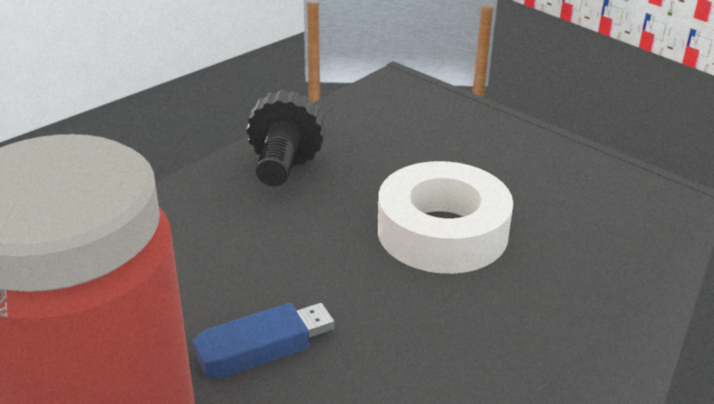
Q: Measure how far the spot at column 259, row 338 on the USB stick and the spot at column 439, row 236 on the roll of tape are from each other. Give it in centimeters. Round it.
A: 9 cm
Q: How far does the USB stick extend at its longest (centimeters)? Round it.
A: 5 cm
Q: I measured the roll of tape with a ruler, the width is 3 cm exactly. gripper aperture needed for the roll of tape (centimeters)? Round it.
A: 3 cm
